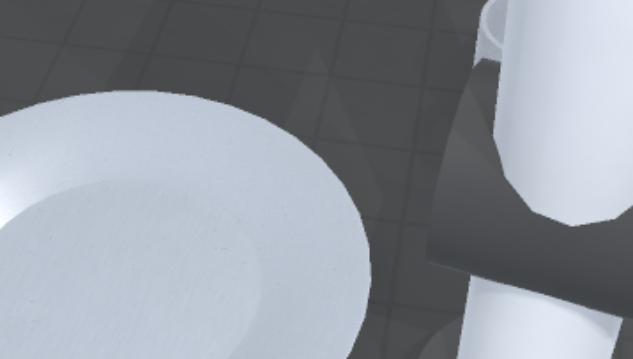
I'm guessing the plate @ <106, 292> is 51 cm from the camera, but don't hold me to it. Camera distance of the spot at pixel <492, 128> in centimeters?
~42.7 cm

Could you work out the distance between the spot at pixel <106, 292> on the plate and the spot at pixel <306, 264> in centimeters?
~10.3 cm

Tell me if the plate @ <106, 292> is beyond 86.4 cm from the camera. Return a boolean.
False

